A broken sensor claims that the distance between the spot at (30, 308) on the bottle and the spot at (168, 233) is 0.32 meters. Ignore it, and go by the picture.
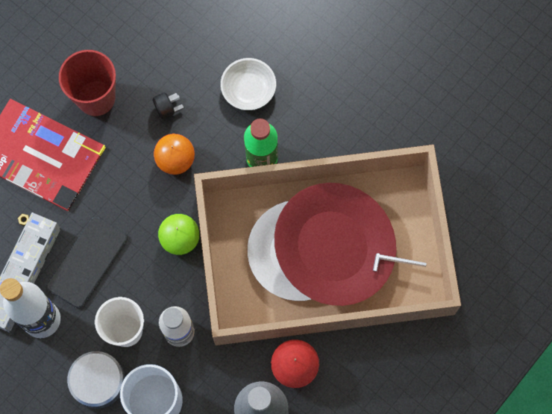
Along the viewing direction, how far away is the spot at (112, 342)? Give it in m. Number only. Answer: 1.89
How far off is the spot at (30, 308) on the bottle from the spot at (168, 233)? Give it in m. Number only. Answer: 0.26
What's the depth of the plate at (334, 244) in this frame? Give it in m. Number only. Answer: 1.98
